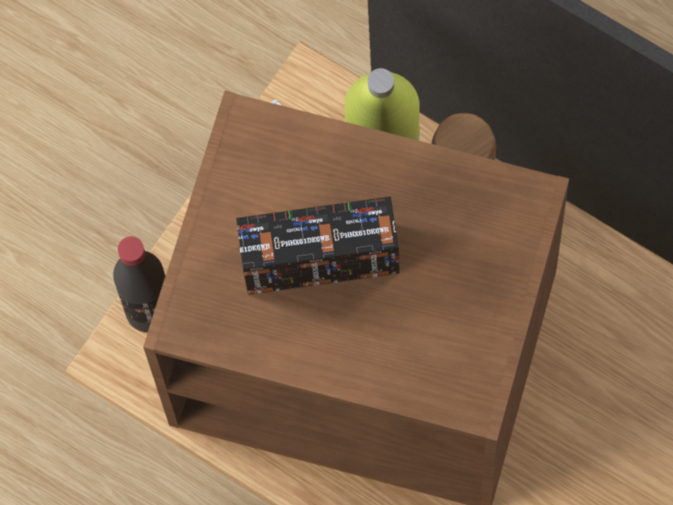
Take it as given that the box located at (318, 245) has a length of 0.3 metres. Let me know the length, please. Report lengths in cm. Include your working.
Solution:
Real span = 30.0 cm (your figure)
There's nothing to calculate: the length is 30.0 cm.
